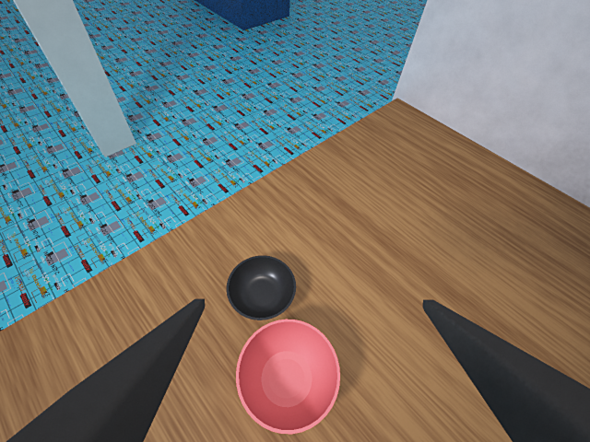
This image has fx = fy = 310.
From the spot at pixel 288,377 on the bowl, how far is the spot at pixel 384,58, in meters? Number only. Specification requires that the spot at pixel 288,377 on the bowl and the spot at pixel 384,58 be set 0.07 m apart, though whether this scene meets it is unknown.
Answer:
2.34
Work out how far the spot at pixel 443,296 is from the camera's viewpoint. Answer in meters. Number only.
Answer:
0.44
